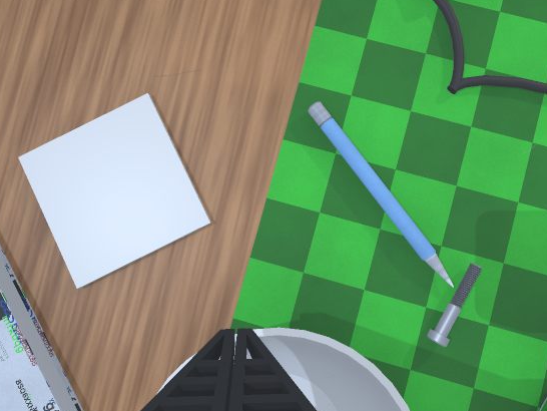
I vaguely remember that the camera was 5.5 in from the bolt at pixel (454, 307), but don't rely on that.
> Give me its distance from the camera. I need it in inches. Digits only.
8.1
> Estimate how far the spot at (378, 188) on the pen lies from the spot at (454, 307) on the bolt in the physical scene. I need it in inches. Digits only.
2.5
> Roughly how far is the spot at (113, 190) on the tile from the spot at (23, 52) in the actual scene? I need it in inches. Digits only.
3.5
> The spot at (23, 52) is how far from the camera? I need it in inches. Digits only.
8.9
